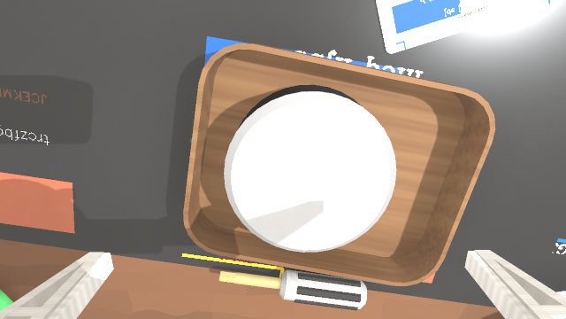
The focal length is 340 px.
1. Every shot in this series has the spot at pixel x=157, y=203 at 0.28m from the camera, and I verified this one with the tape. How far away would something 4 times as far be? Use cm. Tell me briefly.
It works out to 112 cm.
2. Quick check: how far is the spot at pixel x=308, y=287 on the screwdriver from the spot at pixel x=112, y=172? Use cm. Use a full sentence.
Going straight from the spot at pixel x=308, y=287 on the screwdriver to the spot at pixel x=112, y=172 covers 18.2 cm.
